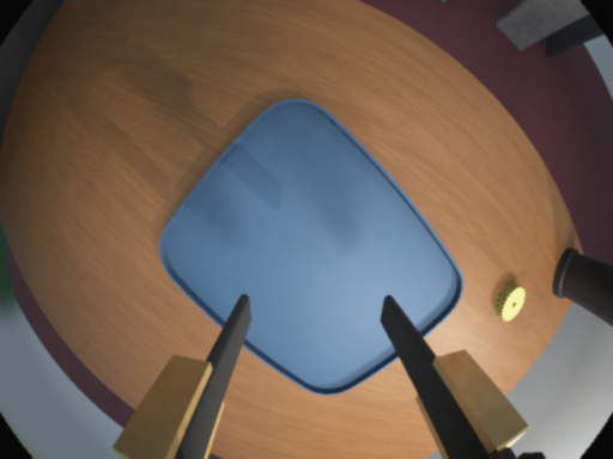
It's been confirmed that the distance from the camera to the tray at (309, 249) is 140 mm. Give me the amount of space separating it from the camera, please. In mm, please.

140

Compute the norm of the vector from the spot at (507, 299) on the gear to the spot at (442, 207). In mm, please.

115

